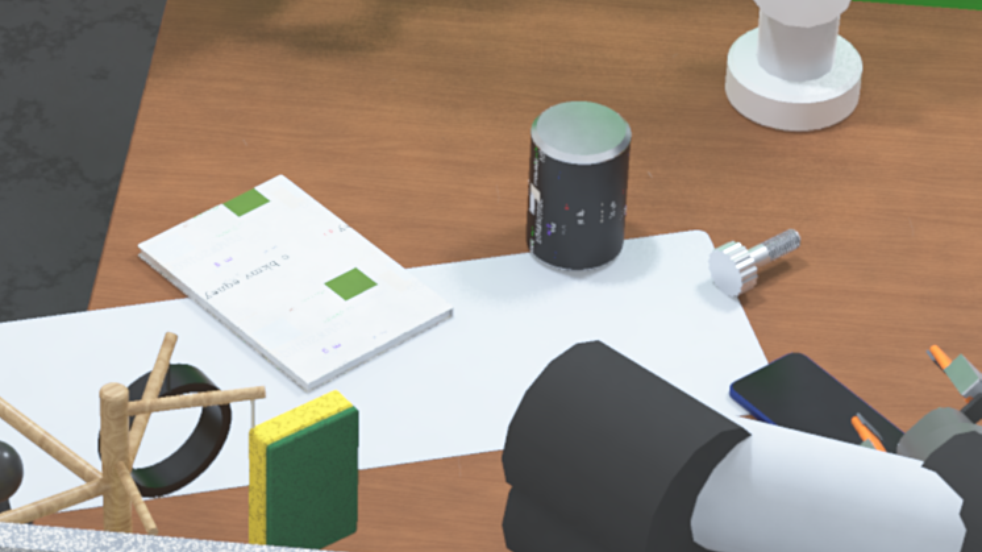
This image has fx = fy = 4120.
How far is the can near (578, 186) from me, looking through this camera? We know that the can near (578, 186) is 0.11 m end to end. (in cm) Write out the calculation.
True size = 11.0 cm (from the question)
Endpoints: (573, 271), (583, 101)
Apparent size = sqrt((583 - 573)^2 + (271 - 101)^2) = 170 px
Distance from the camera = focal length * true size / apparent size = 4120 * 11.0 / 170 = 266.6 cm
